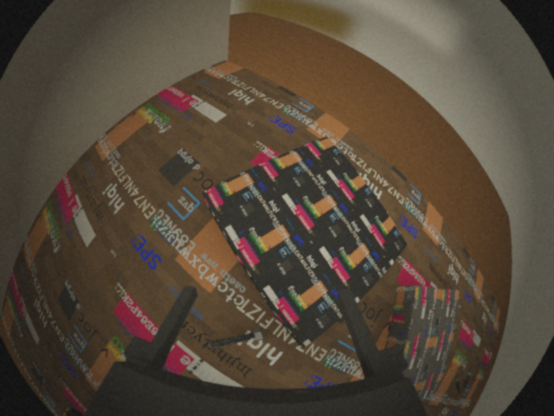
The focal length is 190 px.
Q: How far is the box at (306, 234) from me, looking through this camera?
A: Approximately 20.1 cm
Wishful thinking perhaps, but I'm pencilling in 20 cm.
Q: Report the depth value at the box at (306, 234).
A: Approximately 20.1 cm
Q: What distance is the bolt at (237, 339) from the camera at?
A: Approximately 17.9 cm
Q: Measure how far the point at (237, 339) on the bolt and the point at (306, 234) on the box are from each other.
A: Approximately 14.6 cm
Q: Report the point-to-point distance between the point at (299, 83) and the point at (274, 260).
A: Approximately 212 cm
